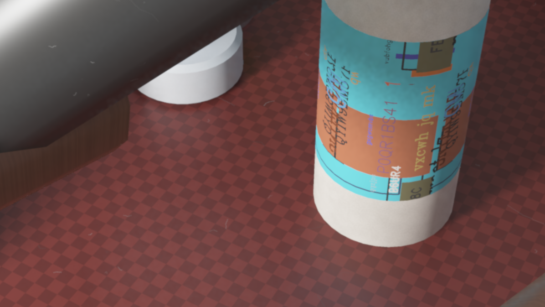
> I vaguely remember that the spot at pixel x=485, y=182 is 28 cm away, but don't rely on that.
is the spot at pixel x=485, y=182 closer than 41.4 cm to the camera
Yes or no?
no
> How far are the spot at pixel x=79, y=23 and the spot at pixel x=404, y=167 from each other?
From the spot at pixel x=79, y=23 to the spot at pixel x=404, y=167 it is 32.2 cm.
